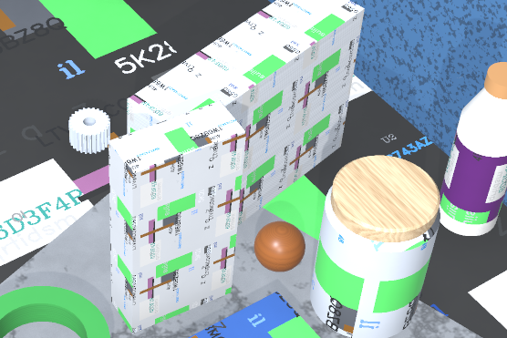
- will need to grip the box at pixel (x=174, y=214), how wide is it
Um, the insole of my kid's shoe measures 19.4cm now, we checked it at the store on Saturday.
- 10cm wide.
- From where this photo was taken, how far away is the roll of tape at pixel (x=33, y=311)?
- Approximately 101.4cm.
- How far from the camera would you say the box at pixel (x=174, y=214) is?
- It's roughly 93.4cm from the lens.
